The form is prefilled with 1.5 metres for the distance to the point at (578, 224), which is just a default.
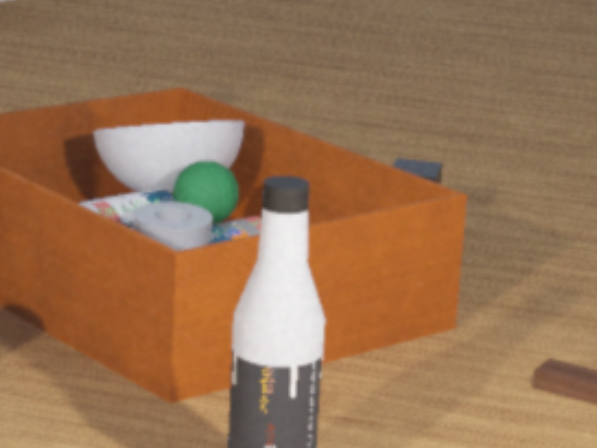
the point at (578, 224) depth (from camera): 2 metres
